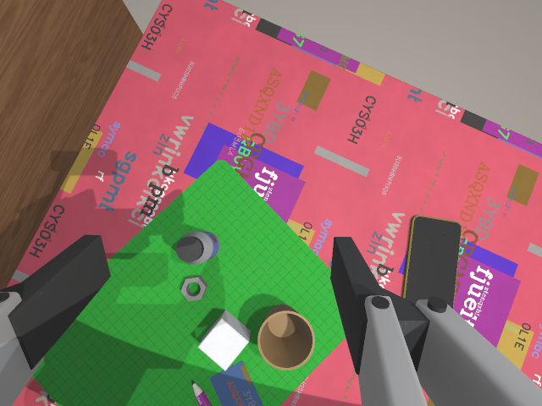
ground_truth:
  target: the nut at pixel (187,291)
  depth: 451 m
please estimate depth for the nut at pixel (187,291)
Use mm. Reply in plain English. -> I think there's been a mix-up: it looks like 451 millimetres, not 451 m.
